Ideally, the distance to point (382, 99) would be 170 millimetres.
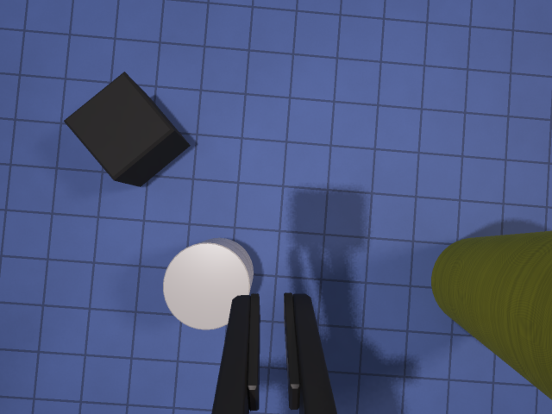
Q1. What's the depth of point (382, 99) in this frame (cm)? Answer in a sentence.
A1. In camera coordinates, point (382, 99) has a depth of 22.6 cm.

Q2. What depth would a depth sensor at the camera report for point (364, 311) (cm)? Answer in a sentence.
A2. The distance from the camera to point (364, 311) is 22.1 cm.

